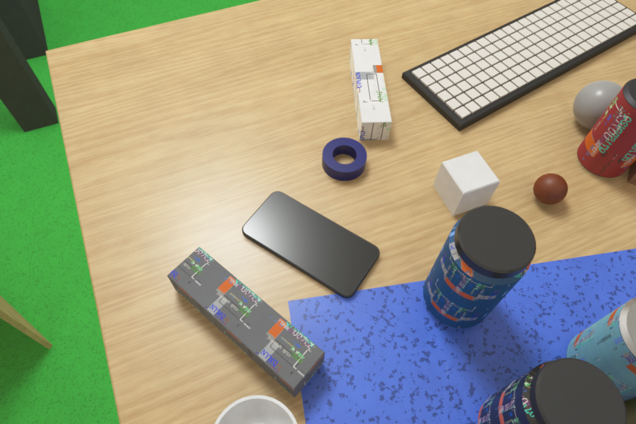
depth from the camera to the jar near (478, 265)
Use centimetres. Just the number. 41.5
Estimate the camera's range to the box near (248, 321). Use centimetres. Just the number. 48.7
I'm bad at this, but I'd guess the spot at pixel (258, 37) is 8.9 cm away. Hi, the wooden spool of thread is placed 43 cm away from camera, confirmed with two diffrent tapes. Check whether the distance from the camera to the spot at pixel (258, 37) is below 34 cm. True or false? False.
